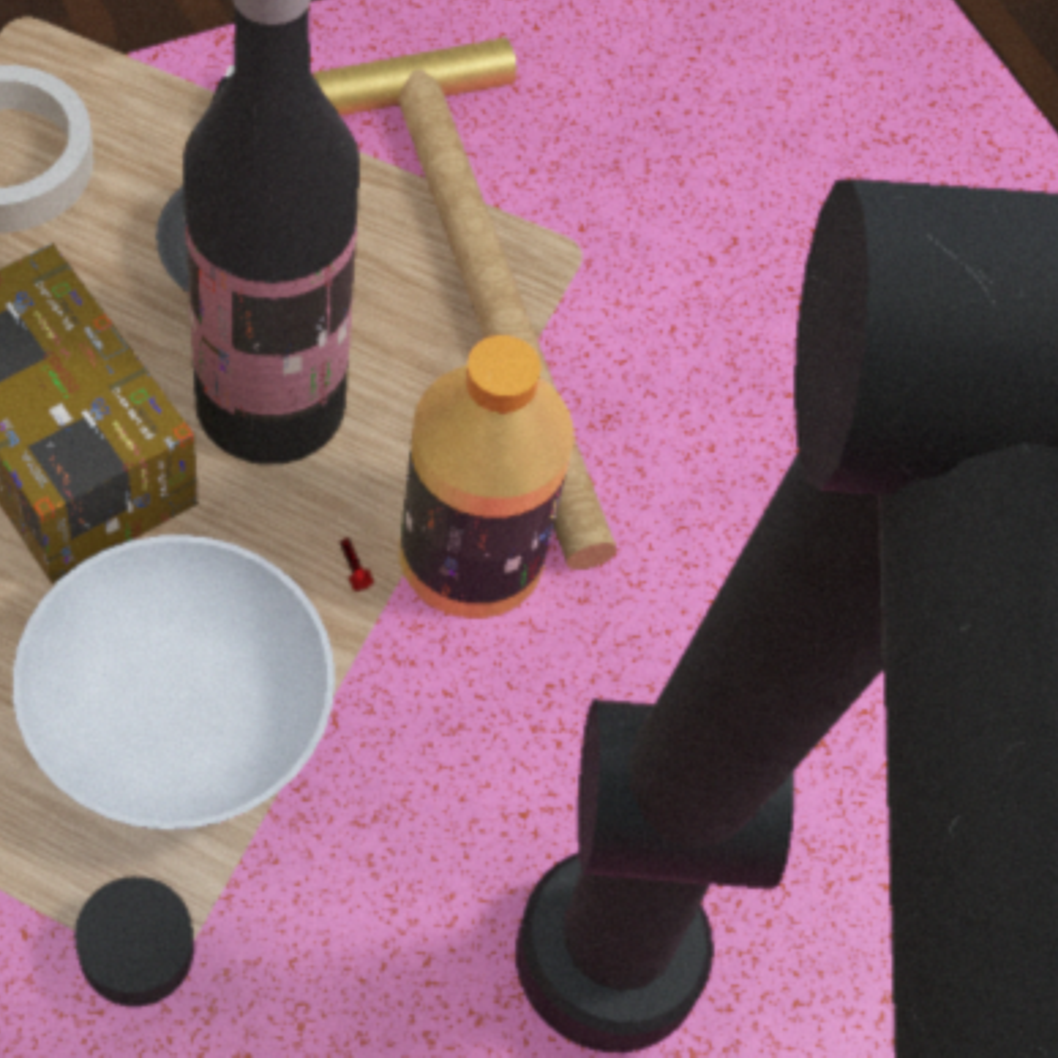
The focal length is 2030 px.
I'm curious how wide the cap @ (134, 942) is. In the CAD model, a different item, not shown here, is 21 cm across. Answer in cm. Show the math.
Distance: about 84.7 cm
Edges: (74, 940), (192, 940)
Size in pixels = 192 - 74 = 118 px
True size = distance * size in pixels / focal length = 84.7 * 118 / 2030 = 4.9 cm
